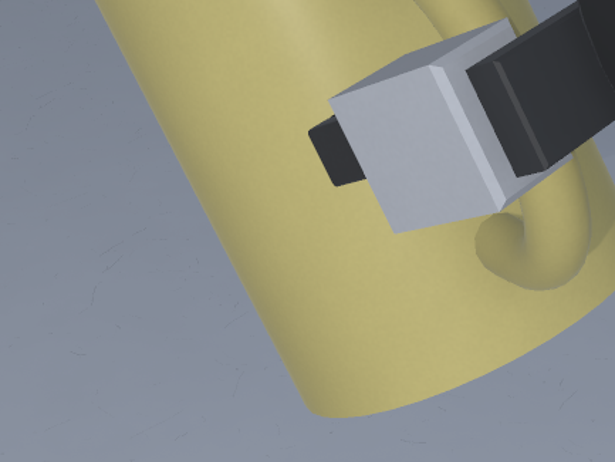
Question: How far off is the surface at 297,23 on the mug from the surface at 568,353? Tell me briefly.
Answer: About 489 millimeters apart.

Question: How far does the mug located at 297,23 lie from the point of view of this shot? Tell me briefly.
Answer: Close to 232 millimeters.

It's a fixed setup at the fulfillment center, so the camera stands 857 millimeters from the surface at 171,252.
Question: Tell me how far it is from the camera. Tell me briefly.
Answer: It's 857 millimeters away.

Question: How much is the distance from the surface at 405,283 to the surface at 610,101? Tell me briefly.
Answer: It comes to 75 millimeters.

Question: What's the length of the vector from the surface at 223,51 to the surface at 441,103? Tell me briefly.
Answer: It comes to 76 millimeters.

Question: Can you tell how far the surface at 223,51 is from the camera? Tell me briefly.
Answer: 254 millimeters.

